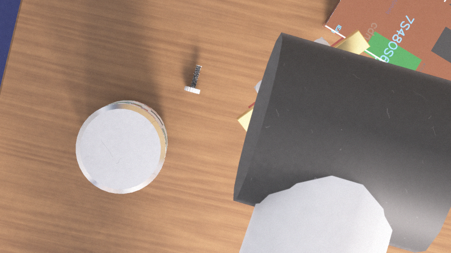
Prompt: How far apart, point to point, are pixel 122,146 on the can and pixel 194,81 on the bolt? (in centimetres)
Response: Roughly 12.9 centimeters.

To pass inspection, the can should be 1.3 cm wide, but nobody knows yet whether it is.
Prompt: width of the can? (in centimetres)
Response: 7.5 centimeters

